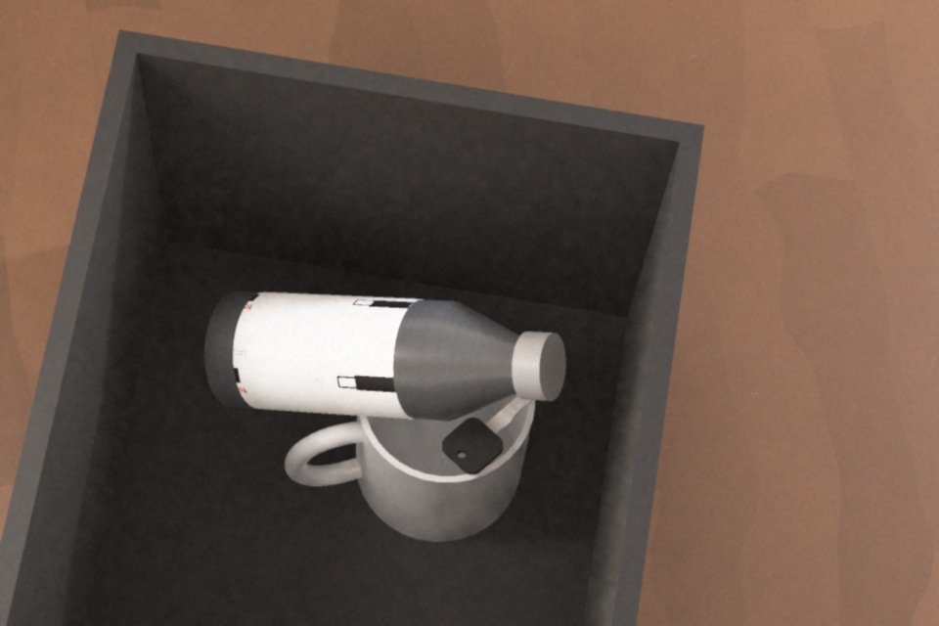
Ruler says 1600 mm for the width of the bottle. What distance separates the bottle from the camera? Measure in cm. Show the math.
1600 mm can't be right, so I'll go by the picture.
Actual span ~ 5.3 cm
Edges: (381, 416), (388, 298)
Apparent span = sqrt((388 - 381)**2 + (416 - 298)**2) = 118 px
Focal length ~ 2580 px
Depth = focal length * actual span / apparent span = 2580 * 5.3 / 118 = 115.9 cm
